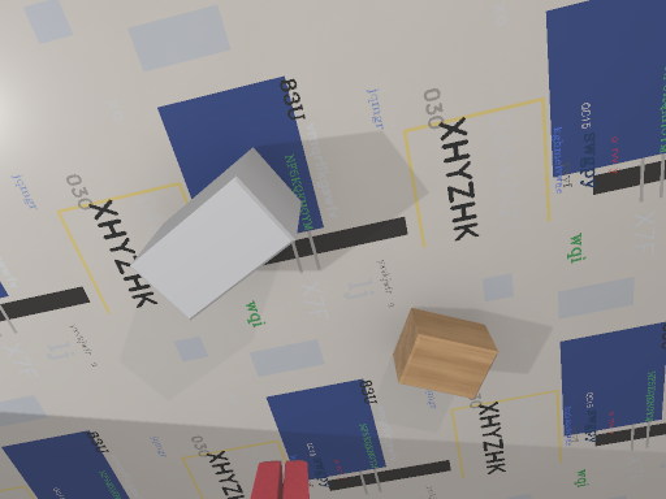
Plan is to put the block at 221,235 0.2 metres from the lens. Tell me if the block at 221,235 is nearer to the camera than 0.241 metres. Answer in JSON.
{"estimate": true}
